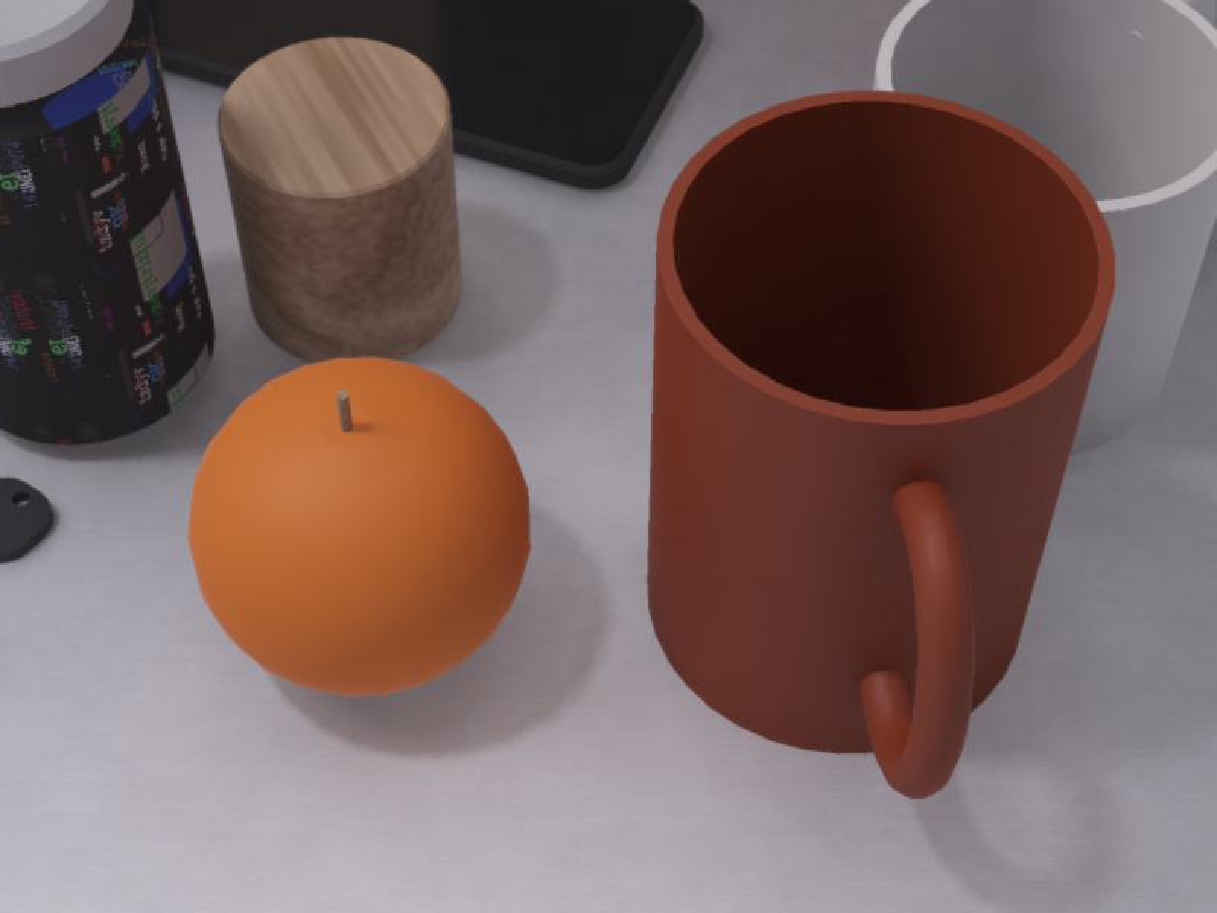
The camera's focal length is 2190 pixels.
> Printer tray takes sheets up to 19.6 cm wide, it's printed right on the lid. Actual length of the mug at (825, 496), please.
13.7 cm
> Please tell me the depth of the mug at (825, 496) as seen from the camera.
39.3 cm
